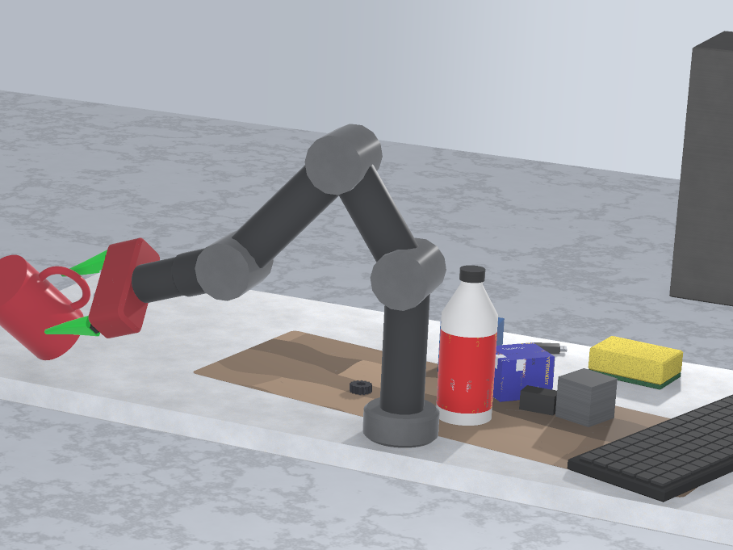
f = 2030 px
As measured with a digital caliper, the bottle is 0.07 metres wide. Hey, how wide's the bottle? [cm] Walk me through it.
Actual size ≈ 7.0 cm, as given
There's nothing to calculate: the width is 7.0 cm.
